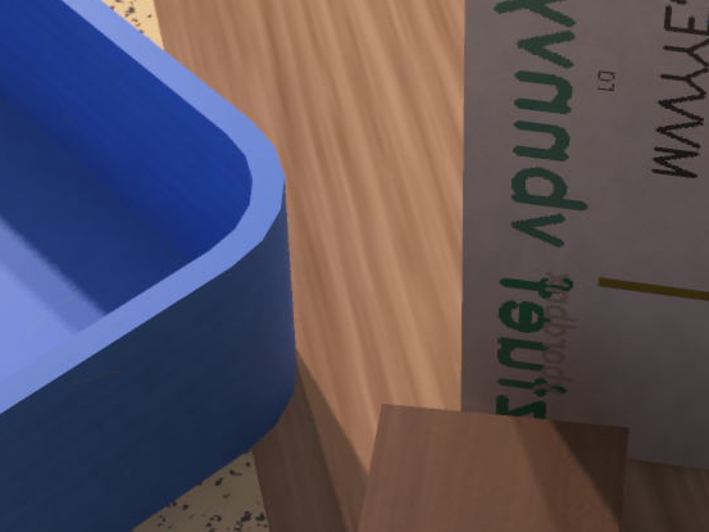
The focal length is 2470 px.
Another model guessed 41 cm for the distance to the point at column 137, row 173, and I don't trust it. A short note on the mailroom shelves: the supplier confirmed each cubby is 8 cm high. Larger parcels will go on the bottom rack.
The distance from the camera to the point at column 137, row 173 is 34 cm.
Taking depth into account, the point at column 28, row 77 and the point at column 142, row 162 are 3 cm apart.
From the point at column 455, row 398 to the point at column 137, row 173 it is 5 cm.
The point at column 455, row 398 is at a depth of 32 cm.
